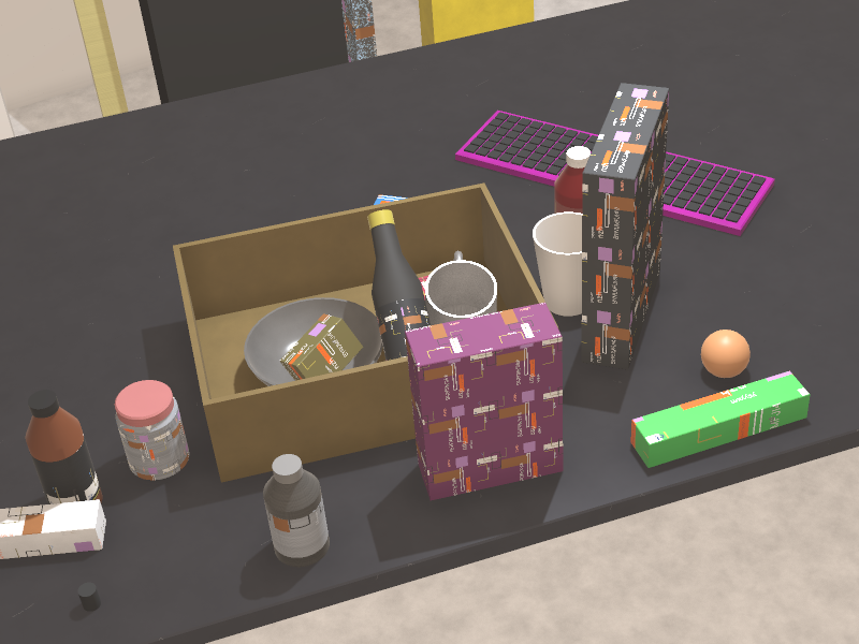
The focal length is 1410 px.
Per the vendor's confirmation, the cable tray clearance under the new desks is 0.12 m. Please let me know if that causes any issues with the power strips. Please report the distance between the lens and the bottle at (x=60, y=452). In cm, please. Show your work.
Actual size ≈ 5.6 cm
Opposite edges: (33, 458), (85, 441)
Size in pixels = √((85 - 33)² + (458 - 441)²) = 55 px
Distance = focal length × actual size / size in pixels = 1410 × 5.6 / 55 = 143.6 cm
